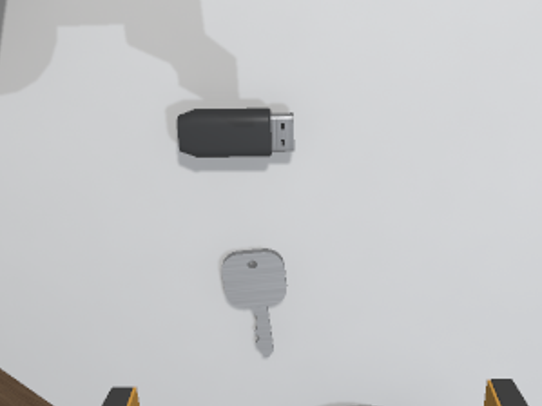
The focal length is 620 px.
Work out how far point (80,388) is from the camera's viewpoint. ~28.9 cm
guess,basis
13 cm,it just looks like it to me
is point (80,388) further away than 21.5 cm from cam yes
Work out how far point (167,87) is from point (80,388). ~14.9 cm
